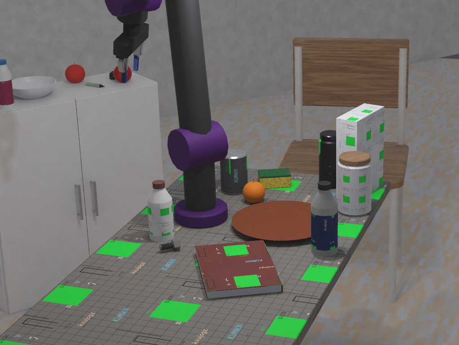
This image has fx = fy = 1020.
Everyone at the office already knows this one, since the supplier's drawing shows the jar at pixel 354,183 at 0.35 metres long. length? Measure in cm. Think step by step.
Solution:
Real span = 35.0 cm (as stated)
No estimate is needed, so the answer is 35.0 cm.
